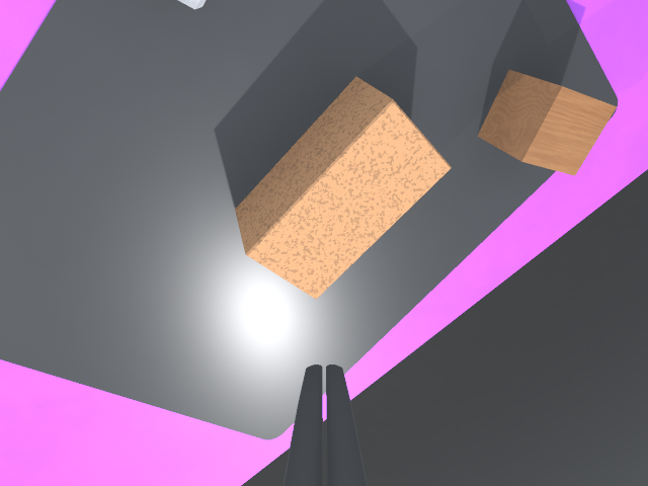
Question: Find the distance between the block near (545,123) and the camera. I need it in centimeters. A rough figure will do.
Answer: Maybe 21 centimeters.

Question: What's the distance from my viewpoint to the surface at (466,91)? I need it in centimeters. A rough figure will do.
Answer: Approximately 24 centimeters.

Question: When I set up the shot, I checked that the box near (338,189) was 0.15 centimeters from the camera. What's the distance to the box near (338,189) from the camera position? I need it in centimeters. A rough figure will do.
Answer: It looks closer to 19 centimeters, so I'd double-check that 0.15 centimeters.

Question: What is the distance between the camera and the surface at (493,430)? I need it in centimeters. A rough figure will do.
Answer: It's 172 centimeters away.

